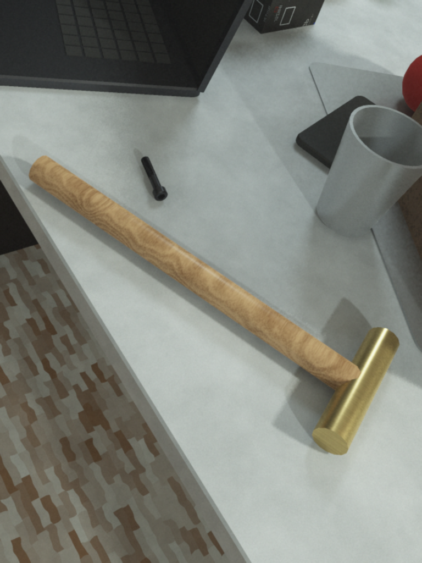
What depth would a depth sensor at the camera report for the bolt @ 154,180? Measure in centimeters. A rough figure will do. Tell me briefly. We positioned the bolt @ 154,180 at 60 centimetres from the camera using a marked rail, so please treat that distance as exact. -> That's given as 60 centimetres.
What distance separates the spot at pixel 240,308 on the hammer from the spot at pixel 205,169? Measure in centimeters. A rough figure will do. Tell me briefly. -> I get 20 centimetres.
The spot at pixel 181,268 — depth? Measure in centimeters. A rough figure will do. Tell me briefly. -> Depth: 52 centimetres.
